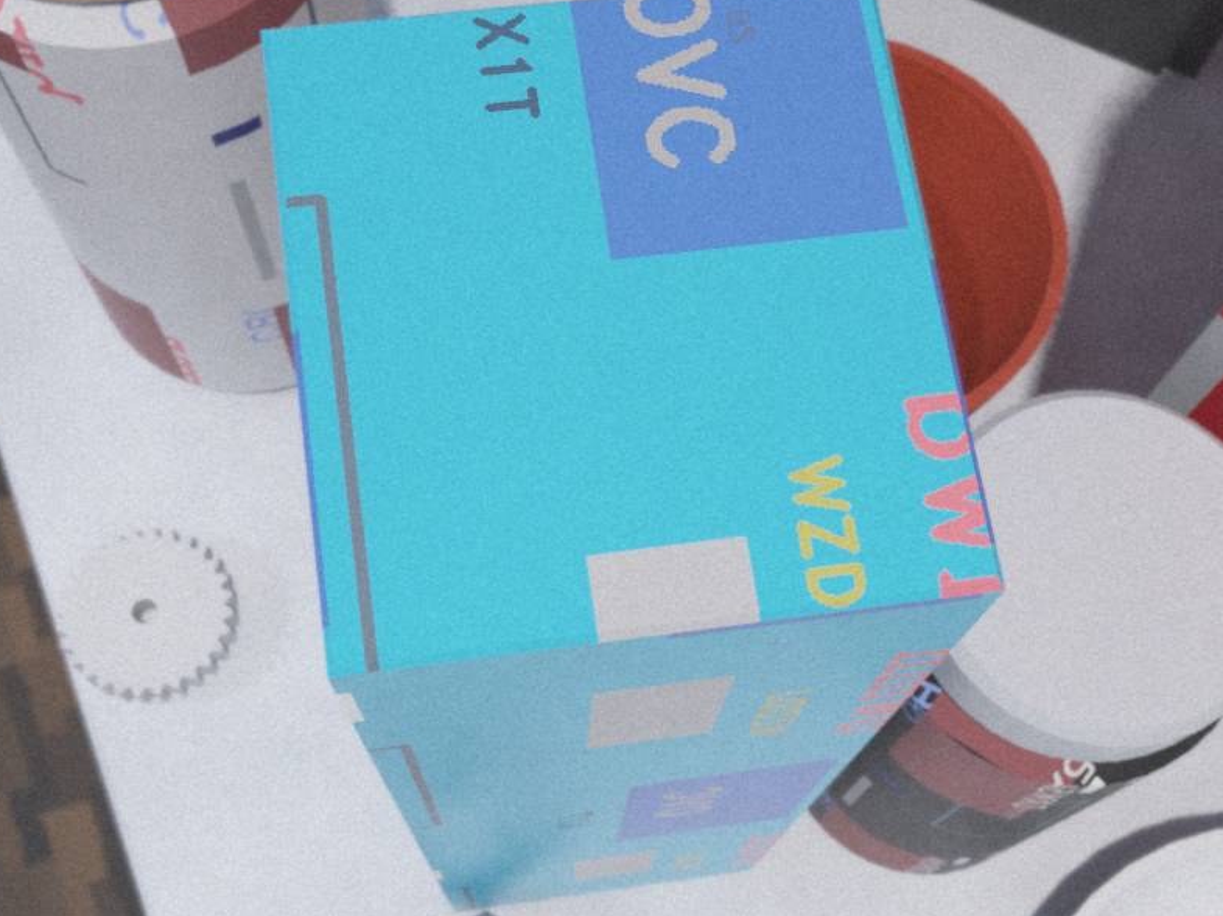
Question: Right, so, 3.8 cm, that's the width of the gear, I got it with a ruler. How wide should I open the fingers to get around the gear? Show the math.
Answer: Real span = 3.8 cm (your figure)
There's nothing to calculate: the width is 3.8 cm.
